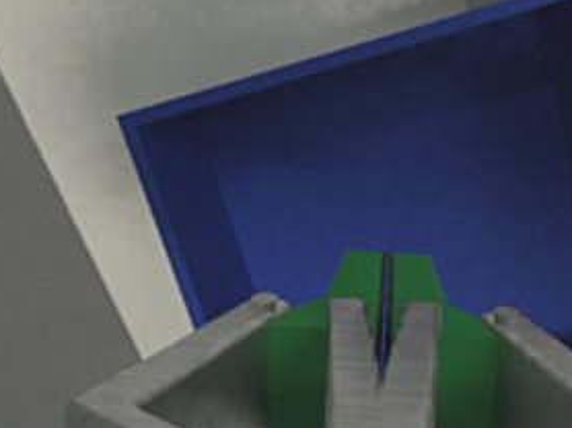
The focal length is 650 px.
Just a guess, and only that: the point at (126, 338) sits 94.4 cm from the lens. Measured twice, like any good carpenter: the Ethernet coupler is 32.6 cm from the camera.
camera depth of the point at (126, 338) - 123.4 cm.
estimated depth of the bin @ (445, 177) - 27.1 cm.
